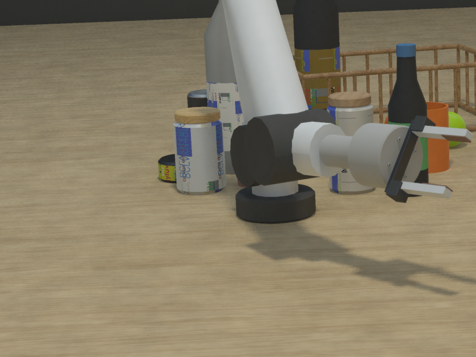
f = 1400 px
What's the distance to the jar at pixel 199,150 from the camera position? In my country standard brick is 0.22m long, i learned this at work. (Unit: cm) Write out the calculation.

True span ≈ 7.7 cm
Endpoints: (174, 152), (223, 149)
Apparent span = √((223 - 174)² + (152 - 149)²) = 49 px
Depth = focal length × true span / apparent span = 1400 × 7.7 / 49 = 220.0 cm
